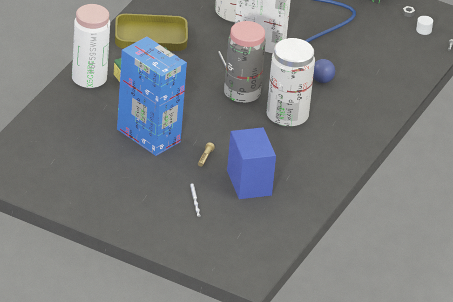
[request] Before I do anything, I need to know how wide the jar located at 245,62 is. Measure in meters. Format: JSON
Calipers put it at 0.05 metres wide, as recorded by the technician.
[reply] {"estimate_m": 0.05}
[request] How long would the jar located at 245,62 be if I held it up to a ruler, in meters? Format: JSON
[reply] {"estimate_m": 0.12}
